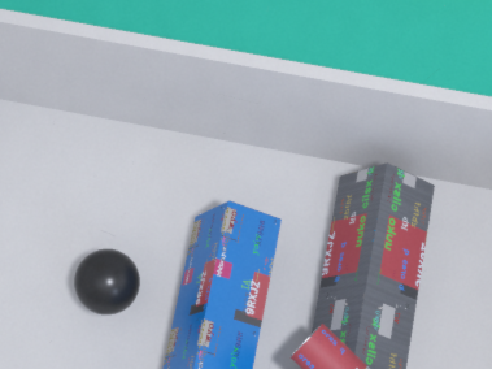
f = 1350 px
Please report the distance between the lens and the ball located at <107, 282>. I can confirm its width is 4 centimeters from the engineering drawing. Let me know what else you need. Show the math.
Real size ≈ 4.0 cm (your figure)
Edge pixels: (84, 305), (129, 259)
Size in pixels = √((129 − 84)² + (305 − 259)²) = 64 px
Depth = focal length × real size / size in pixels = 1350 × 4.0 / 64 = 84.4 cm
